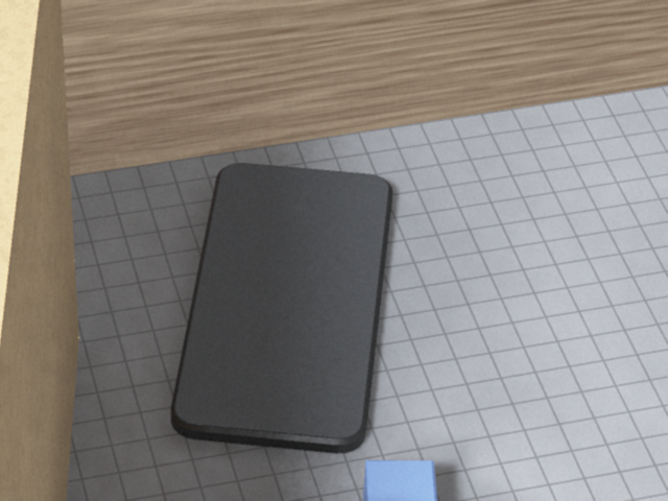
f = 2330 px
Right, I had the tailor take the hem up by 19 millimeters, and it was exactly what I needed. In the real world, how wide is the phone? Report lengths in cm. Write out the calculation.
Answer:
Distance ≈ 92.2 cm
Opposite edges: (192, 296), (378, 317)
Span in pixels = √((378 - 192)² + (317 - 296)²) = 187 px
Real span = distance · span in pixels / focal length = 92.2 · 187 / 2330 = 7.4 cm
